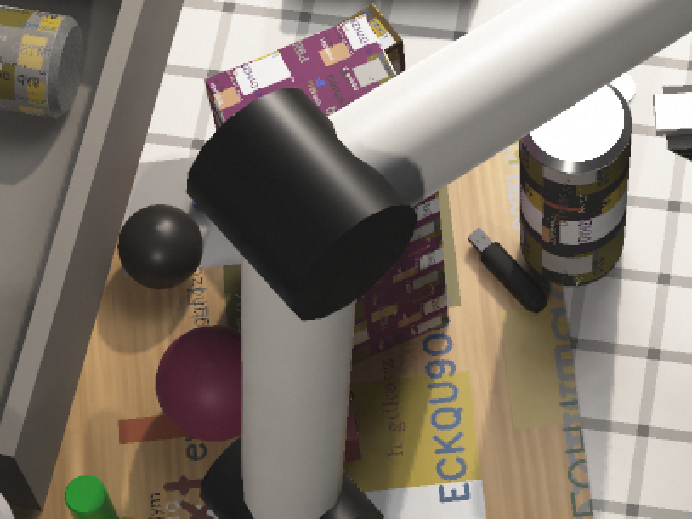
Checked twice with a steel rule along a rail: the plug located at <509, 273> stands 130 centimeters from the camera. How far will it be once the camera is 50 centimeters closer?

80 centimeters

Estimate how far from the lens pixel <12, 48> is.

132.7 centimeters

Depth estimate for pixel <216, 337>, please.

125.1 centimeters

